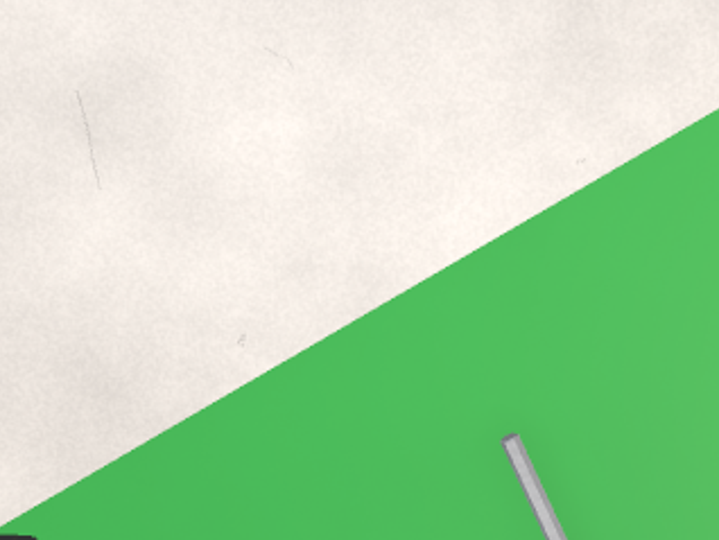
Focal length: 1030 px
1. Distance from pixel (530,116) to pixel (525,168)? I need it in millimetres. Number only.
9
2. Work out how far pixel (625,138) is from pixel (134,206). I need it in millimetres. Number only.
83
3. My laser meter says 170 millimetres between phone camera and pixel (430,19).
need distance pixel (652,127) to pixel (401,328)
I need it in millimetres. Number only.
56
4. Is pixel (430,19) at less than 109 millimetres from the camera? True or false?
false
